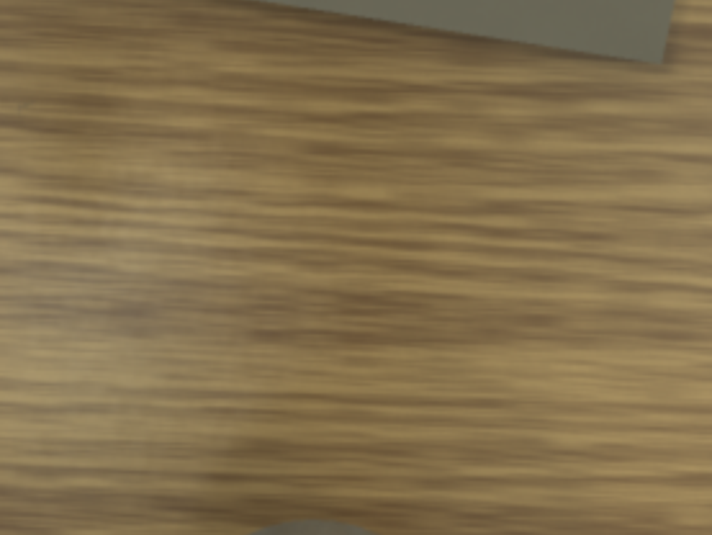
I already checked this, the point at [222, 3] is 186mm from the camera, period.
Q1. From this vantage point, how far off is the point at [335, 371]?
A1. About 198mm

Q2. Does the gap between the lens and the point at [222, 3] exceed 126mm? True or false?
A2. True

